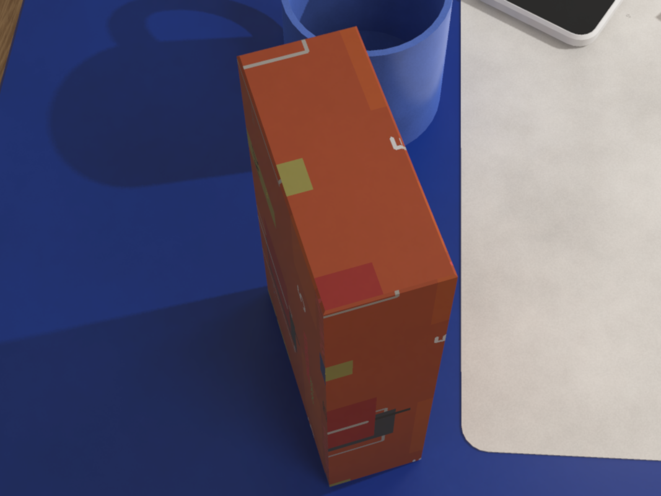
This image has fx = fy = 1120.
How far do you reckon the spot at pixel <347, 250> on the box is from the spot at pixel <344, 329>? around 2.3 cm
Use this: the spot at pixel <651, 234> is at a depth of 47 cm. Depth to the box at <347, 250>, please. around 29.2 cm
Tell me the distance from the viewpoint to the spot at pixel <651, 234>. 47 cm
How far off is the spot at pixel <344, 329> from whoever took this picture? around 29.6 cm
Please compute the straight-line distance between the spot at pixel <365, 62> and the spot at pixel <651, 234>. around 20 cm
